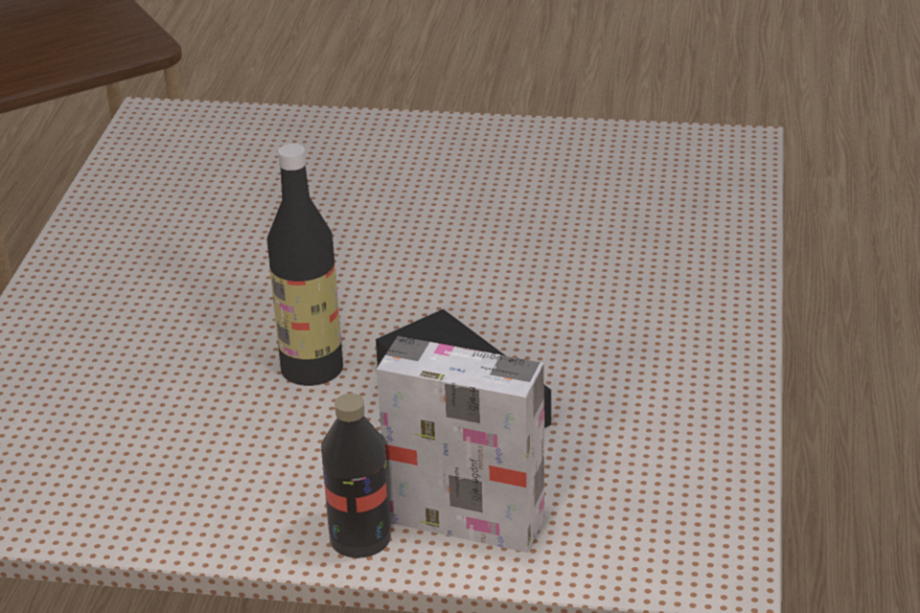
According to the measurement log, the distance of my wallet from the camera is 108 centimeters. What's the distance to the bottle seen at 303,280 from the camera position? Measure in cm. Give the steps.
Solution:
Actual size ≈ 7.6 cm
Edge pixels: (269, 268), (335, 261)
Apparent size = sqrt((335 - 269)^2 + (268 - 261)^2) = 66 px
Focal length ≈ 1800 px
Distance from the camera = focal length * actual size / apparent size = 1800 * 7.6 / 66 = 207.3 cm
